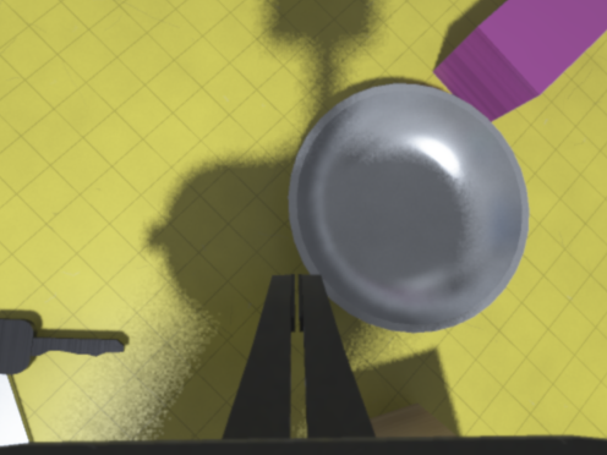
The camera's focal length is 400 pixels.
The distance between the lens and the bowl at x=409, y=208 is 17 centimetres.
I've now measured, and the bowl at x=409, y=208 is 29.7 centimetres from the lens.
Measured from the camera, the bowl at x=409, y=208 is 29.7 centimetres away.
